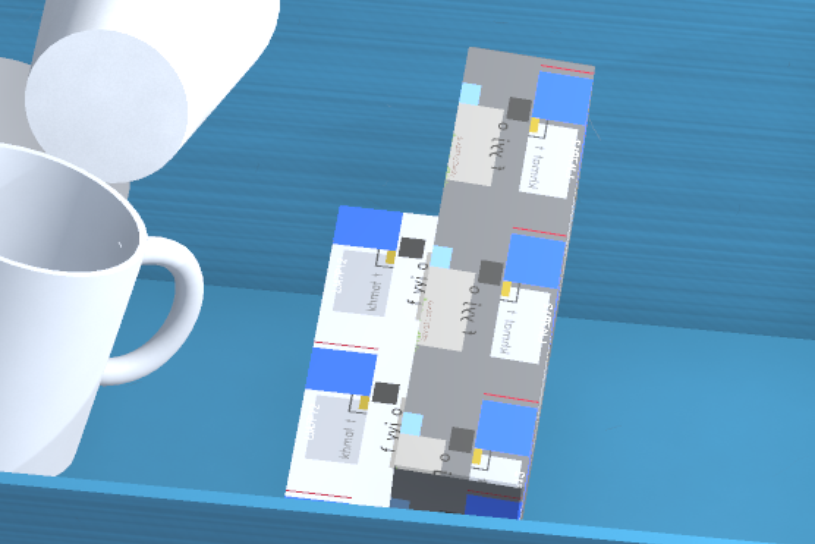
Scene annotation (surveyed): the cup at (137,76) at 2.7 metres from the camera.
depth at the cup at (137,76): 2.7 metres
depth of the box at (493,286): 2.65 metres
